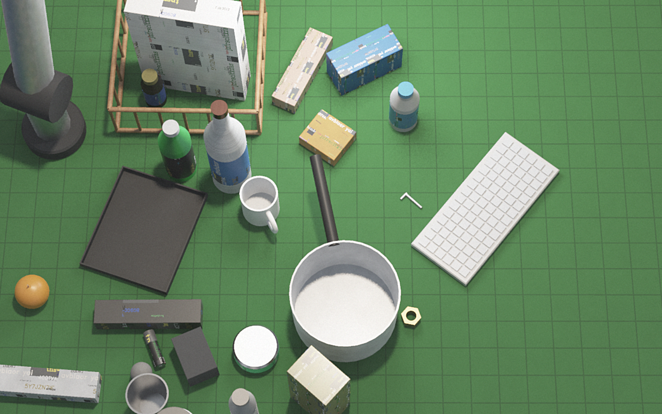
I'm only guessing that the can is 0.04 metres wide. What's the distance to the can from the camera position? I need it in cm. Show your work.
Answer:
Real span: about 8.4 cm
Edges: (232, 348), (279, 348)
Apparent span = 279 - 232 = 47 px
Focal length: about 1380 px
Distance = focal length * real span / apparent span = 1380 * 8.4 / 47 = 246.6 cm
